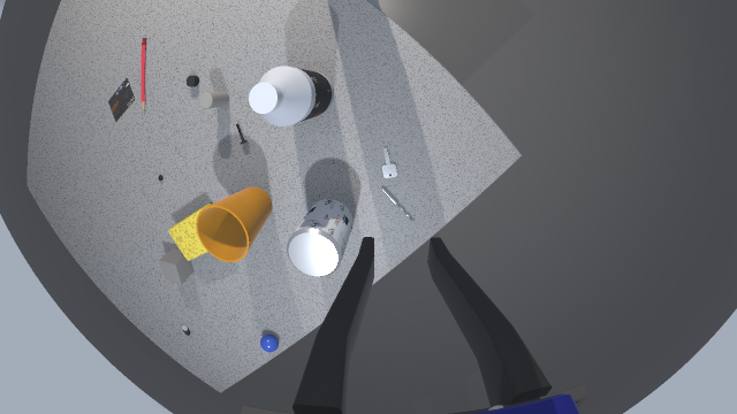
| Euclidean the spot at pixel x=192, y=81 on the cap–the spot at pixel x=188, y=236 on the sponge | 27.5 cm |
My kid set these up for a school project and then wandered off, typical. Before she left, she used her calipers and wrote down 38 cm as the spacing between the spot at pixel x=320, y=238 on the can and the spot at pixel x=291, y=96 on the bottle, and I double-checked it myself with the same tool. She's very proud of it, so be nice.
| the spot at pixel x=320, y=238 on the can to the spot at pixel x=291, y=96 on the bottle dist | 38 cm |
